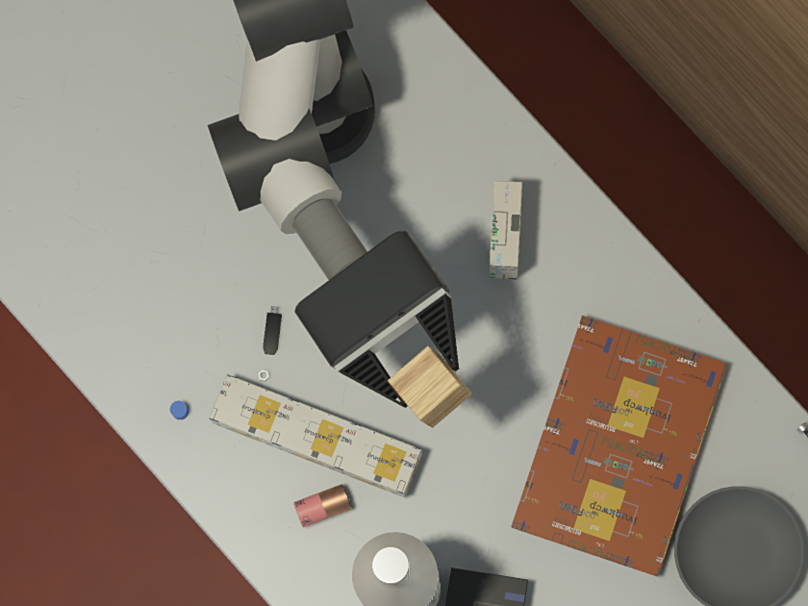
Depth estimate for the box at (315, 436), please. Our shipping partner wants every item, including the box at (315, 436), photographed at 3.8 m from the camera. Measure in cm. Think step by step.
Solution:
True span ≈ 4.7 cm
Endpoints: (306, 459), (324, 412)
Span in the image = √((324 - 306)² + (459 - 412)²) = 50 px
Focal length ≈ 2580 px
Distance = focal length · true span / span in the image = 2580 · 4.7 / 50 = 242.5 cm
